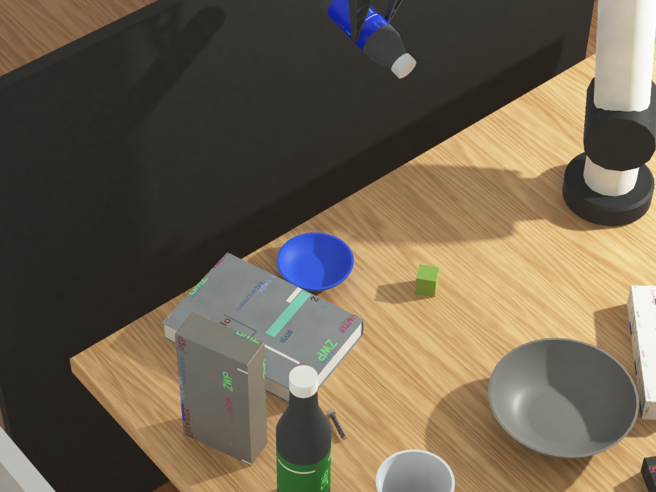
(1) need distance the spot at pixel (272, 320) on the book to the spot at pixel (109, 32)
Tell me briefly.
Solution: 0.4 m
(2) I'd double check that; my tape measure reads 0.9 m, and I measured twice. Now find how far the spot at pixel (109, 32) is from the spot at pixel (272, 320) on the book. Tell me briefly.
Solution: It's 0.9 m.
